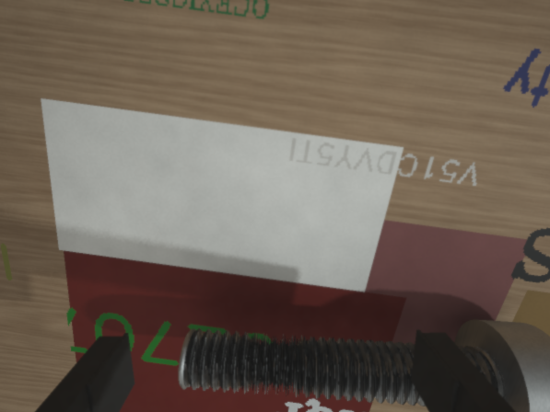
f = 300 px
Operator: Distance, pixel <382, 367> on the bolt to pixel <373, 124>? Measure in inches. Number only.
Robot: 3.1
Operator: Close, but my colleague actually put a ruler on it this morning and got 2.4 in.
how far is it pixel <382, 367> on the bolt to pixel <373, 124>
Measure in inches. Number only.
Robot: 2.4
